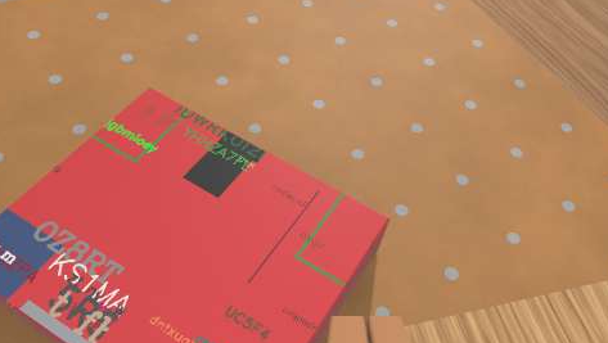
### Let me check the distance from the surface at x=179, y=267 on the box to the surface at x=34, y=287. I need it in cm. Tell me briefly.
I'd say 5.1 centimeters.

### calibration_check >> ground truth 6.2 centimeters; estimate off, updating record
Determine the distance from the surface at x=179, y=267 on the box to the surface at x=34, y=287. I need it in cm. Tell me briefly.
It comes to 6.2 centimeters.

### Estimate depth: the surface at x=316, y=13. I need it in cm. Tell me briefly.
It's 41.3 centimeters away.

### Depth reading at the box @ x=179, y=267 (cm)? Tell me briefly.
The camera is 24 centimeters from the box @ x=179, y=267.

